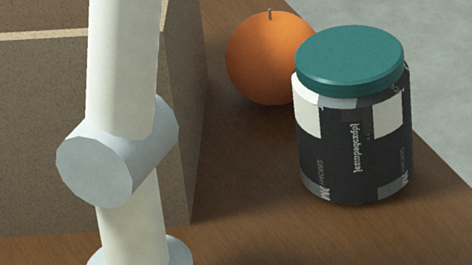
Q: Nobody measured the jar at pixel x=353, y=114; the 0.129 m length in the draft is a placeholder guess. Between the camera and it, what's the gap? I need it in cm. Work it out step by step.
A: Real span ≈ 13.4 cm
Opposite edges: (347, 25), (357, 205)
Span in pixels = √((357 - 347)² + (205 - 25)²) = 180 px
Focal length ≈ 1510 px
Distance from the camera = focal length × real span / span in pixels = 1510 × 13.4 / 180 = 112.4 cm
